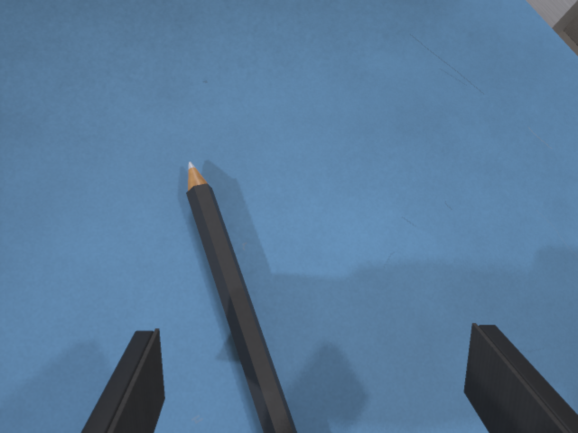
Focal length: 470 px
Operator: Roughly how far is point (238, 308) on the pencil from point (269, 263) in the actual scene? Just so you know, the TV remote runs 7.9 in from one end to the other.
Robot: 0.8 in
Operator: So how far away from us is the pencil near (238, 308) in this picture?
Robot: 5.1 in
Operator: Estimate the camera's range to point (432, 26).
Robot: 8.8 in
